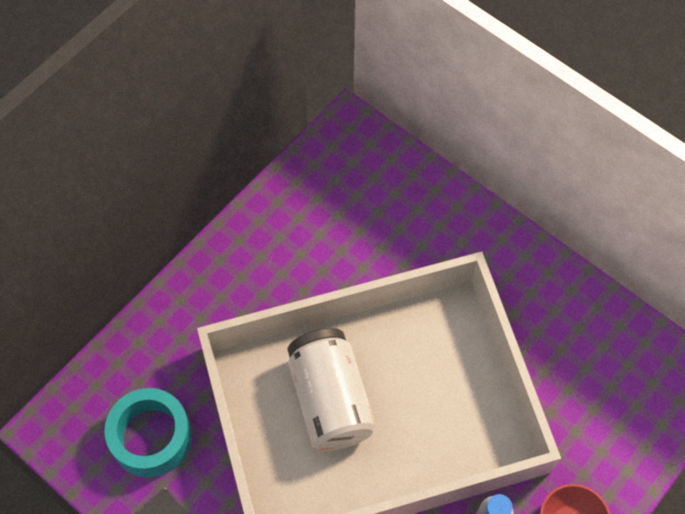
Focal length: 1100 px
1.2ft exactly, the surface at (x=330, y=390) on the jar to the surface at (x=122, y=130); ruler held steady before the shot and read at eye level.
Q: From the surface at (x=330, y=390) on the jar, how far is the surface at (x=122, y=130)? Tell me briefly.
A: 1.2ft, going by the figure you gave.
